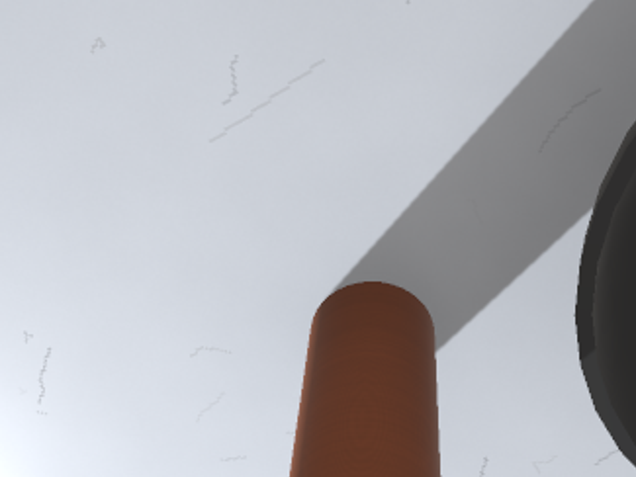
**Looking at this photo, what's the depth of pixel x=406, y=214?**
Pixel x=406, y=214 is at a depth of 22.1cm.

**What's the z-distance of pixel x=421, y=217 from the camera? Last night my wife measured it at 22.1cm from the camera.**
Measured from the camera, pixel x=421, y=217 is 22.1cm away.

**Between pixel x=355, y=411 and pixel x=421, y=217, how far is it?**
In the real scene, pixel x=421, y=217 and pixel x=355, y=411 are separated by 5cm, point to point.

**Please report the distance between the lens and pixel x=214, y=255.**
The distance between the lens and pixel x=214, y=255 is 22.9cm.

